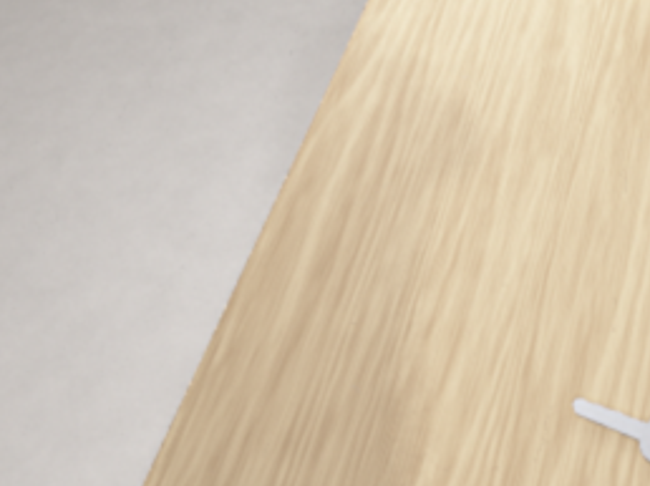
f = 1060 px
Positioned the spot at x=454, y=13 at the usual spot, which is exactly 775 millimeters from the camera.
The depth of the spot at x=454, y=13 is 775 millimeters.
